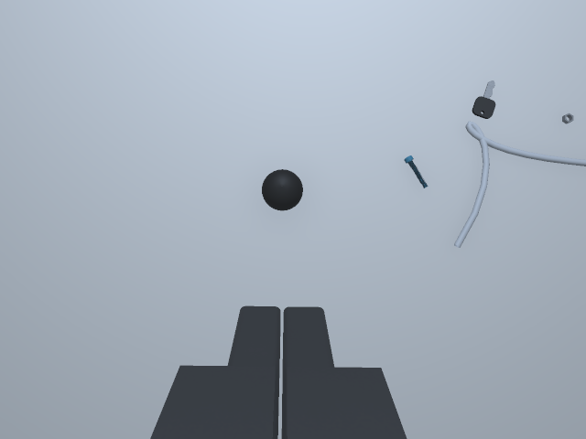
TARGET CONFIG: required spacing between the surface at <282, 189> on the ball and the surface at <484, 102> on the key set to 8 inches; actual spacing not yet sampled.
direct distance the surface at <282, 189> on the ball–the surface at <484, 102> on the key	10 inches
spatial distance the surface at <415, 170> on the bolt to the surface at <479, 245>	4 inches
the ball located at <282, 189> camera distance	16 inches
